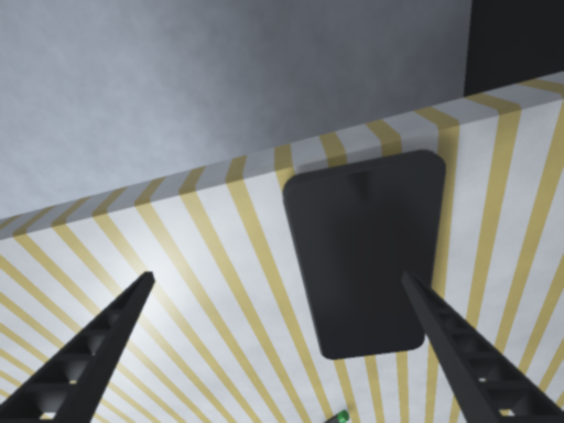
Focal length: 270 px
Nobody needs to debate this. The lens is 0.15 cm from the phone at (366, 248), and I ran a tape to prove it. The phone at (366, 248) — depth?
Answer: 0.15 cm can't be right. It looks like about 0.148 m.
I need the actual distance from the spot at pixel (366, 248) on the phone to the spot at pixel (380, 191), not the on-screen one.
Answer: Approx. 0.035 m.
